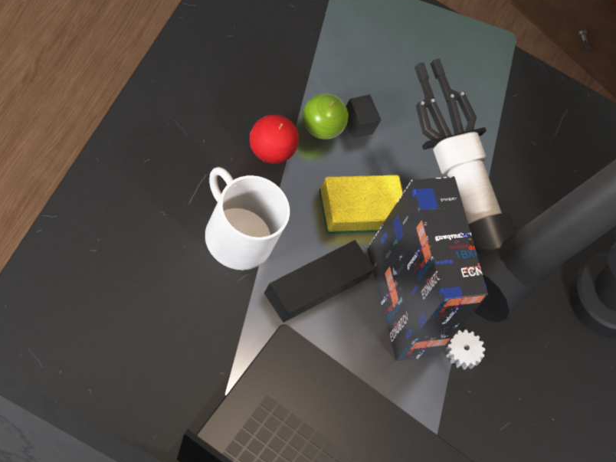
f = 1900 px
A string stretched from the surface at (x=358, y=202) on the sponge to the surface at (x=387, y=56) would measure 0.26 m.
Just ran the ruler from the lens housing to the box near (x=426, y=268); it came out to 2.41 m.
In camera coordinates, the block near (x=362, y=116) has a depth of 2.65 m.
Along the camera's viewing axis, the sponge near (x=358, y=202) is 2.59 m out.
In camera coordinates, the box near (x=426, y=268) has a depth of 2.41 m.
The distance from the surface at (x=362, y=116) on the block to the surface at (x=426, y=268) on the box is 0.33 m.
